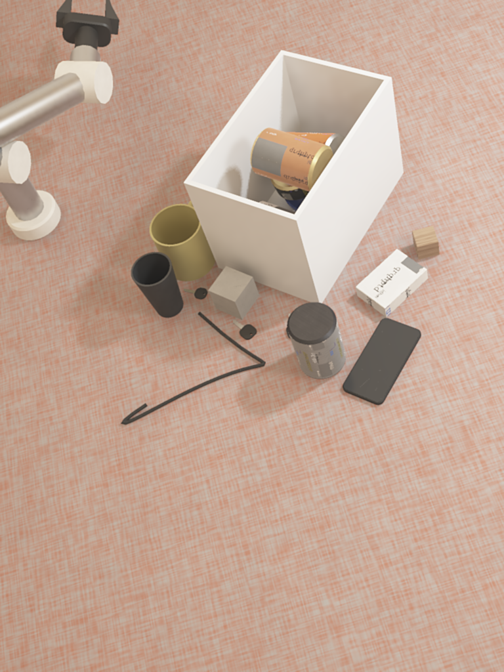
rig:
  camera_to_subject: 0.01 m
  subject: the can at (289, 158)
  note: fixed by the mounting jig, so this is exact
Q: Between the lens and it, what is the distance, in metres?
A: I think there's been a mix-up: it looks like 1.47 m, not 0.01 m.
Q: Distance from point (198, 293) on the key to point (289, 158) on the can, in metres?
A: About 0.3 m
